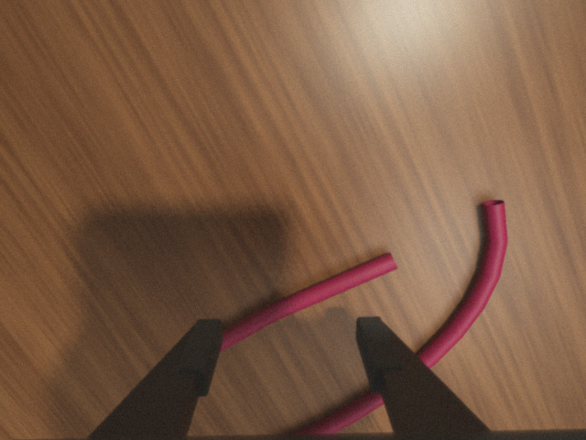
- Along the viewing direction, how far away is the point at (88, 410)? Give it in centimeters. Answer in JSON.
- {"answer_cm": 14.8}
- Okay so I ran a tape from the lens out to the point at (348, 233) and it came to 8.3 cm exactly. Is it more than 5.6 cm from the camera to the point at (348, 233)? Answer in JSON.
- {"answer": true}
